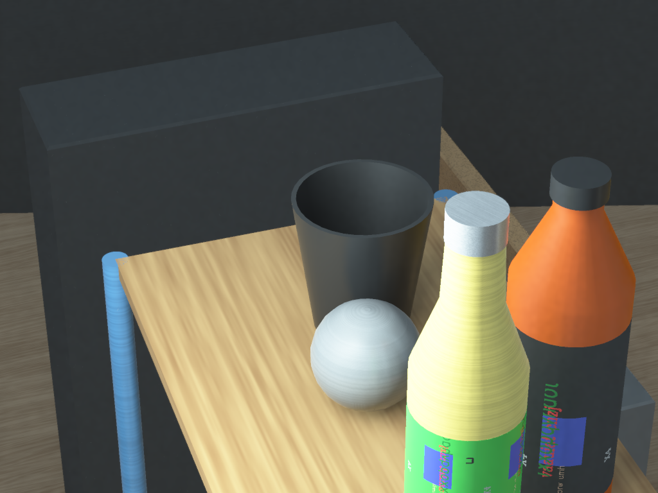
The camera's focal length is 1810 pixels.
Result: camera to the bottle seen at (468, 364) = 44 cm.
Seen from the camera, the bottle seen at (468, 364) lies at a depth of 44 cm.
